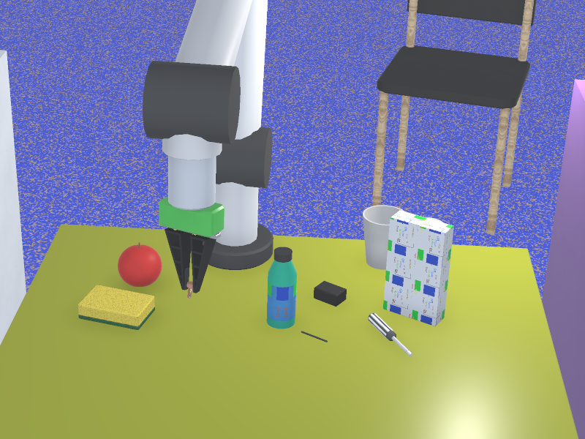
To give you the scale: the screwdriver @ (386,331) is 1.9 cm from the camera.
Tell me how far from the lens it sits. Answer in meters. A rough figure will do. That 1.9 cm doesn't fit this picture. I'd estimate 1.9 meters.
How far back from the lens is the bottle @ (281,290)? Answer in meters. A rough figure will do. 1.9 meters
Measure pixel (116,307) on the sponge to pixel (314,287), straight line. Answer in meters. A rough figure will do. 0.3 meters
